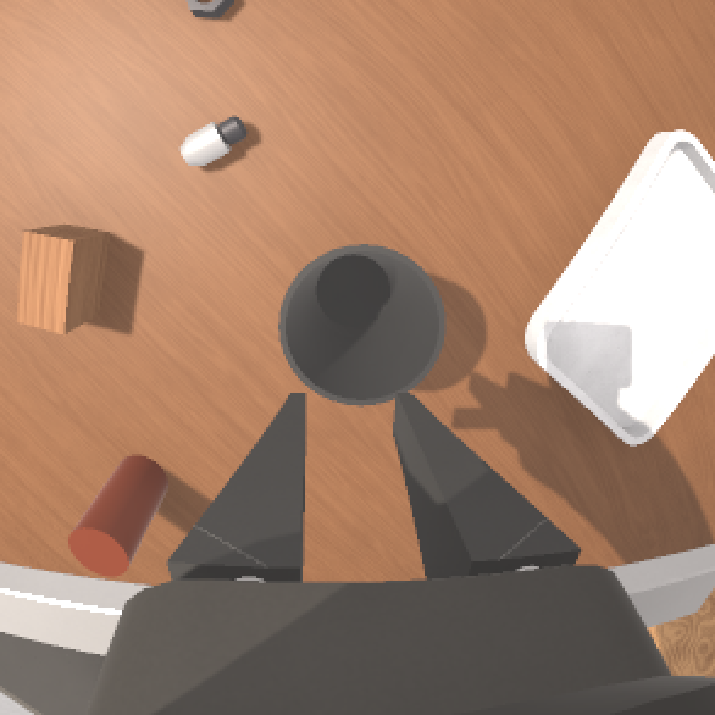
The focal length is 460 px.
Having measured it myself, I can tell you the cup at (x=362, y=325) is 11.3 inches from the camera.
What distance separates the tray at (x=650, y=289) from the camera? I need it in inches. That's 11.4 inches.
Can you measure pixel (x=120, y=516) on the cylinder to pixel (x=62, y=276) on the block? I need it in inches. I get 6 inches.
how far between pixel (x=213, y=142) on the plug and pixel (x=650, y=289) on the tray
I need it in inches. 12 inches
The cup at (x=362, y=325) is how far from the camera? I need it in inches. That's given as 11.3 inches.
